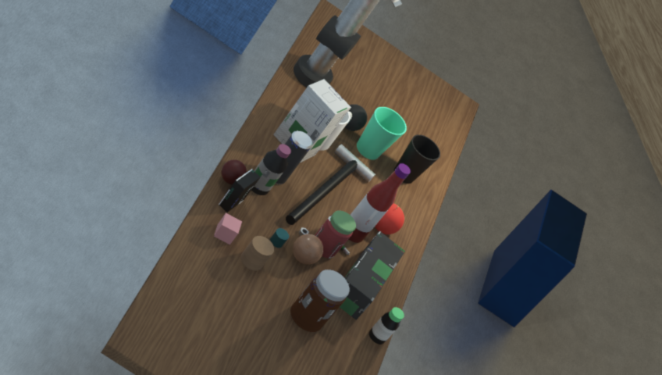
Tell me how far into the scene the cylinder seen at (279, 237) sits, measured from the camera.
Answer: About 10.3 ft from the camera.
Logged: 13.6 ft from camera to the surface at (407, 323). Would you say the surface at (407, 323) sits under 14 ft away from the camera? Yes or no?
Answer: Yes.
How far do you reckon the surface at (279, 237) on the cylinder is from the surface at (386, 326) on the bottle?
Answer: It comes to 0.9 ft.
